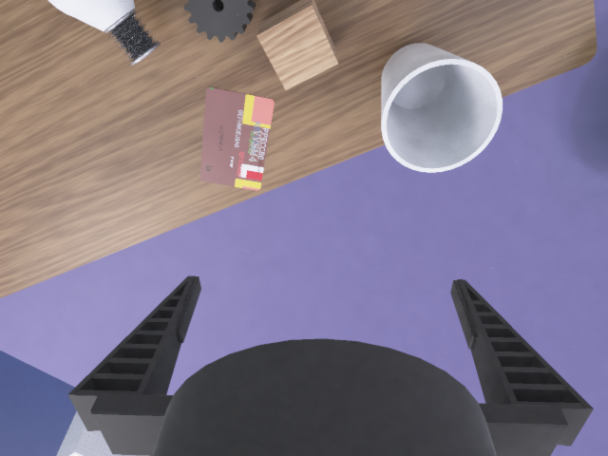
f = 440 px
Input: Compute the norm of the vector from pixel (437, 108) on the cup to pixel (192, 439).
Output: About 12.3 in apart.
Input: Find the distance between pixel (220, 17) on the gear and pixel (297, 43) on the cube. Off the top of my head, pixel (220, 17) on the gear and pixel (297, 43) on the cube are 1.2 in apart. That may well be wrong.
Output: Looks like 2.3 in.
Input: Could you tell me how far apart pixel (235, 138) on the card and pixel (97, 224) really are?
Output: About 6.6 in apart.
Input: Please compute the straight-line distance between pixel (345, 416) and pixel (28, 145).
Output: It comes to 15.6 in.
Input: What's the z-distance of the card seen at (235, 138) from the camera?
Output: 14.6 in.
